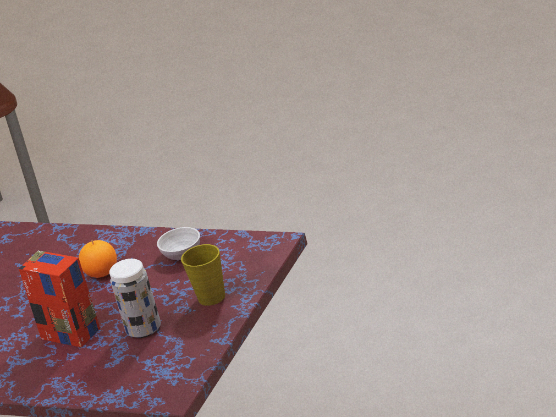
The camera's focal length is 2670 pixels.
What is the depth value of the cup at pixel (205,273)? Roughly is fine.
5 m
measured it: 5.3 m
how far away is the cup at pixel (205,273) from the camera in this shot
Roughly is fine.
5.3 m
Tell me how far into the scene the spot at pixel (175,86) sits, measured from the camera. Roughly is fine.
7.8 m
